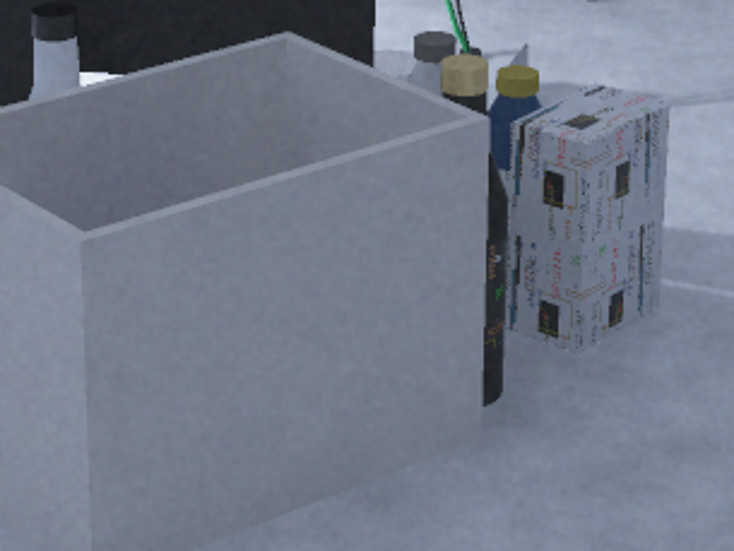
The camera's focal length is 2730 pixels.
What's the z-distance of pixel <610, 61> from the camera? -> That's 7.8 feet.
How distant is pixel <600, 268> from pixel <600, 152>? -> I get 0.3 feet.
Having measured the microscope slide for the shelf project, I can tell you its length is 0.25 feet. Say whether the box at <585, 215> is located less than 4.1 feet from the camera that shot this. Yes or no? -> No.
